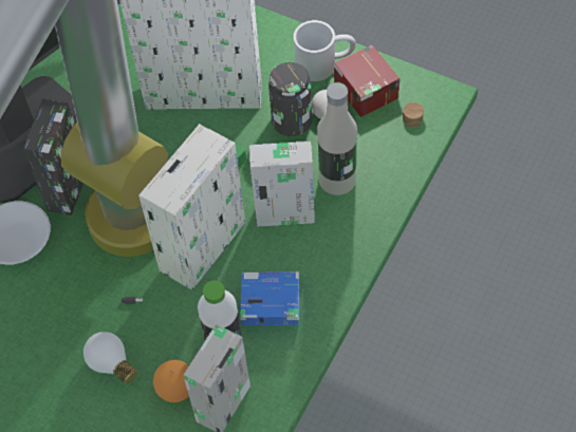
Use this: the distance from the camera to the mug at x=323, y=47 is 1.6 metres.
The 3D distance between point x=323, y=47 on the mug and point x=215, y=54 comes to 0.19 metres.
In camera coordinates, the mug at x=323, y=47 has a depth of 1.6 metres.
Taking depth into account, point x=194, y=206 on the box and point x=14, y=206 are 0.29 metres apart.
